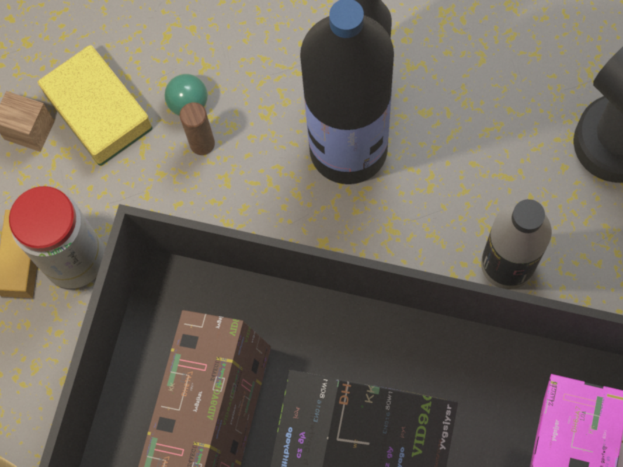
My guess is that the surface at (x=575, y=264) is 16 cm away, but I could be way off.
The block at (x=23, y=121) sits 130.8 cm from the camera.
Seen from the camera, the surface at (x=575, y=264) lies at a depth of 128.9 cm.
